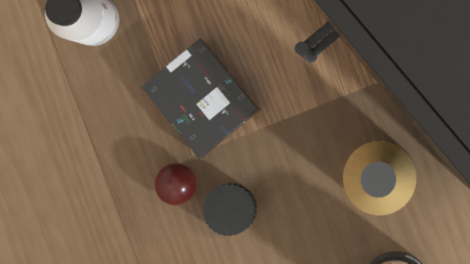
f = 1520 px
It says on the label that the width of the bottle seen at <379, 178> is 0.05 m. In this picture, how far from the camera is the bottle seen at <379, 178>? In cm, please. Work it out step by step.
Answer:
Actual span = 5.0 cm, as given
Opposite edges: (343, 177), (416, 177)
Span in pixels = 416 − 343 = 73 px
Depth = focal length × actual span / span in pixels = 1520 × 5.0 / 73 = 104.1 cm
